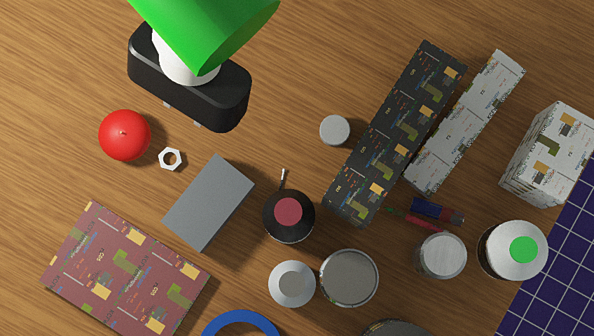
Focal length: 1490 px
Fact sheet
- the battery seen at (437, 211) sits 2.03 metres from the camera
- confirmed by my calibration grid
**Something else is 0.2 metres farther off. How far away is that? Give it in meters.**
2.23 metres.

